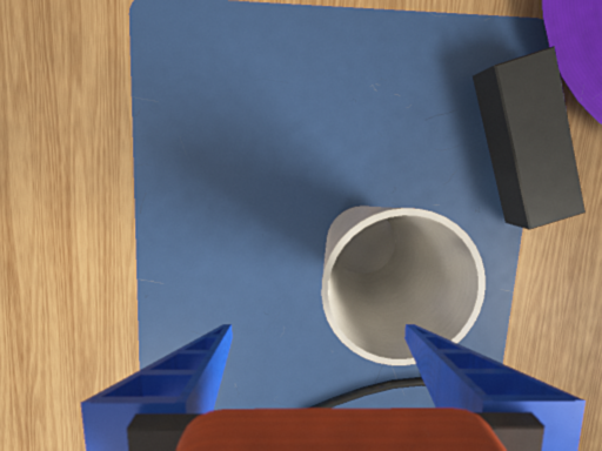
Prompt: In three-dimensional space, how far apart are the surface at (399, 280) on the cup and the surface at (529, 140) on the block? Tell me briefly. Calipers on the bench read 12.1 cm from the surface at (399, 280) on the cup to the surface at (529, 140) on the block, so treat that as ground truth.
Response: Using the given value, 12.1 cm.

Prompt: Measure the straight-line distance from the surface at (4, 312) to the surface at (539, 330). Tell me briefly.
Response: Straight line: 41.3 cm.

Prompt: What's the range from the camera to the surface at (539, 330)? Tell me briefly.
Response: 29.1 cm.

